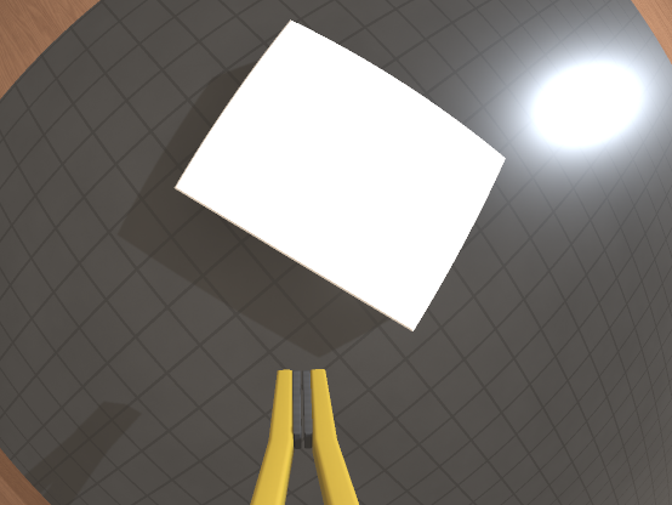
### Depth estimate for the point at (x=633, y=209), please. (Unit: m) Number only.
0.228

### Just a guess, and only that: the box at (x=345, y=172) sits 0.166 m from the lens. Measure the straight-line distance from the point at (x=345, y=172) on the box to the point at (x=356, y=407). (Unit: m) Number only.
0.132

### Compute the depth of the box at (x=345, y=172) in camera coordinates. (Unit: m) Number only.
0.161

